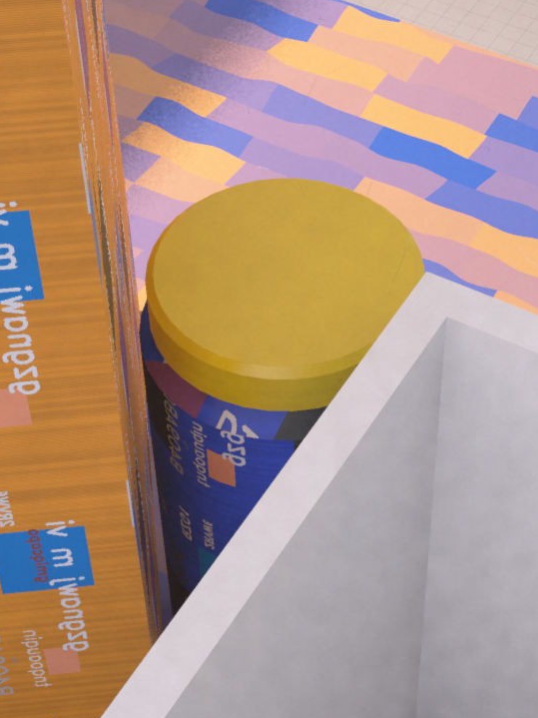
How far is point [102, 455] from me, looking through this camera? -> 36.1 centimetres.
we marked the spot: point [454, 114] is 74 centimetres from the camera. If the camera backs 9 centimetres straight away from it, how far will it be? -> 83 centimetres.
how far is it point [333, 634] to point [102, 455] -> 7.7 centimetres.
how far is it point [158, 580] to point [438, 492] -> 15.1 centimetres.
